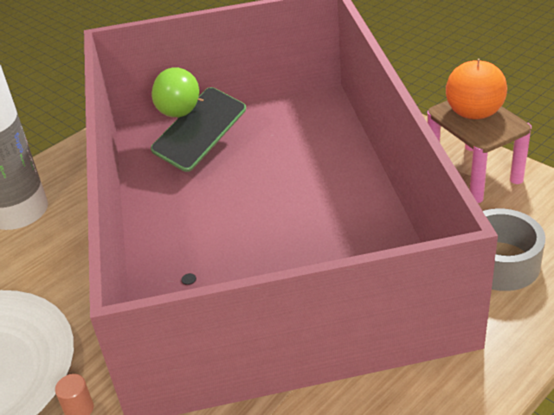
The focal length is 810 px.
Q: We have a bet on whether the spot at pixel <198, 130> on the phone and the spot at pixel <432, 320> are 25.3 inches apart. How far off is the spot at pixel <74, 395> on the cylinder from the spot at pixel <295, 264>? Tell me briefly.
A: Roughly 12.6 inches.
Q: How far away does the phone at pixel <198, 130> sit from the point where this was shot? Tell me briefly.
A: Maybe 46.9 inches.
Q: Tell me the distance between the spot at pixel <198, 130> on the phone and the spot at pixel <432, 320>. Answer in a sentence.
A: My estimate is 19.6 inches.
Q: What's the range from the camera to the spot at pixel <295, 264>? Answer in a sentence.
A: The camera is 40.3 inches from the spot at pixel <295, 264>.
